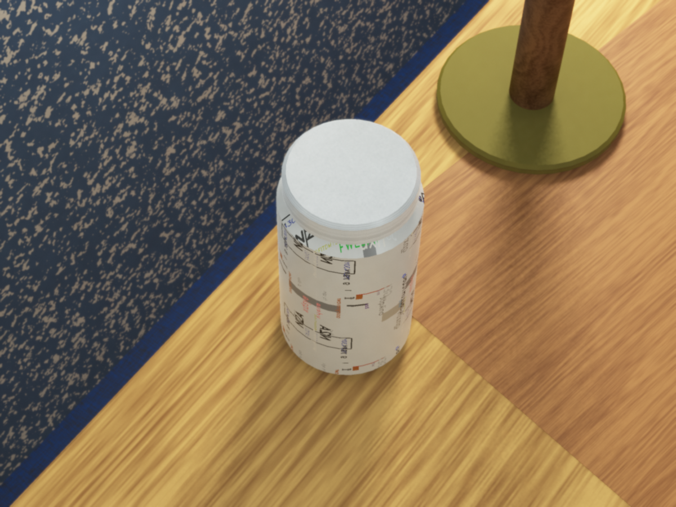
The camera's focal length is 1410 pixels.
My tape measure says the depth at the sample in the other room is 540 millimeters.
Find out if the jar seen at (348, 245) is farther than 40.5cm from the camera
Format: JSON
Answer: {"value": true}
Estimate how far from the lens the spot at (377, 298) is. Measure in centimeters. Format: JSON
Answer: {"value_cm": 66.5}
